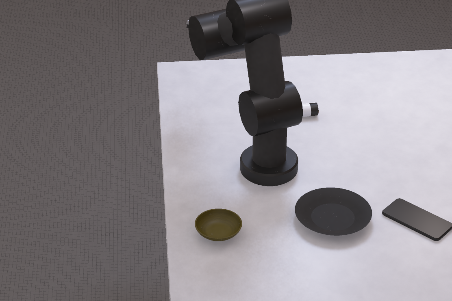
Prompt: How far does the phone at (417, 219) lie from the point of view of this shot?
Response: It's 2.38 metres away.

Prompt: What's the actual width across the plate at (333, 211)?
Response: It's about 0.17 metres across.

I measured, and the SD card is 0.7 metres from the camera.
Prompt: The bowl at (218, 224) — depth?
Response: 2.39 metres from the camera.

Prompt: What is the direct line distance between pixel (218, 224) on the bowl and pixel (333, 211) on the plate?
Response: Approximately 0.26 metres.

